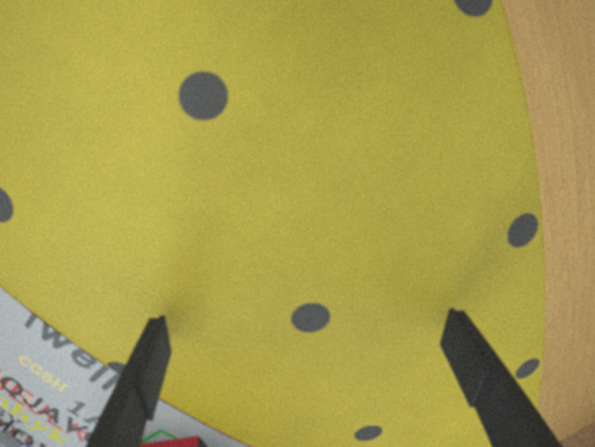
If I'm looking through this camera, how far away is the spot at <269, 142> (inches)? 3.1
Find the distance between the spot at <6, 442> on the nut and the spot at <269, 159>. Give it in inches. 6
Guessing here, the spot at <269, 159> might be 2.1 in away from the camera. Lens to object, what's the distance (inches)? 3.2
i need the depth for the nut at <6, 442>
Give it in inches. 4.6
